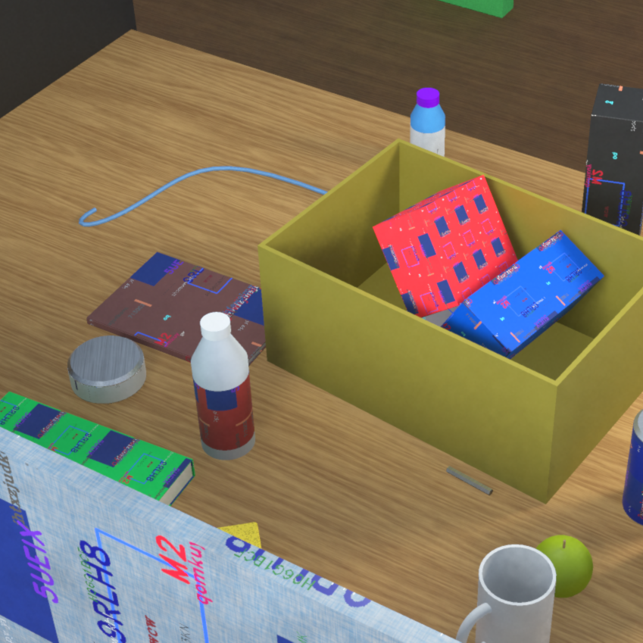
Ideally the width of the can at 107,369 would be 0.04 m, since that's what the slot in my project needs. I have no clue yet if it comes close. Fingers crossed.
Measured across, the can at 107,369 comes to 0.08 m.
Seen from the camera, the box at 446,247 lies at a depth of 1.51 m.
